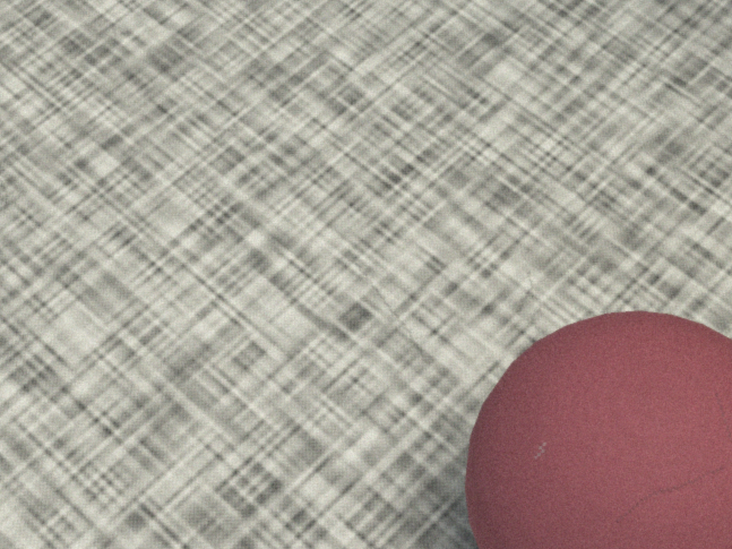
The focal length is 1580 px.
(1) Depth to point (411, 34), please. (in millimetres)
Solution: 266 mm
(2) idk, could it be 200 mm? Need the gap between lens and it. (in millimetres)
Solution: 266 mm
